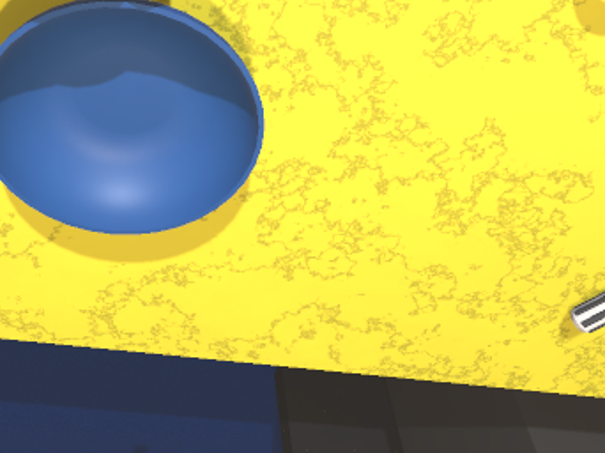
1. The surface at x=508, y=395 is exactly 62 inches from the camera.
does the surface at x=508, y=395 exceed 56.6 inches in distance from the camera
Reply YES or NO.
YES
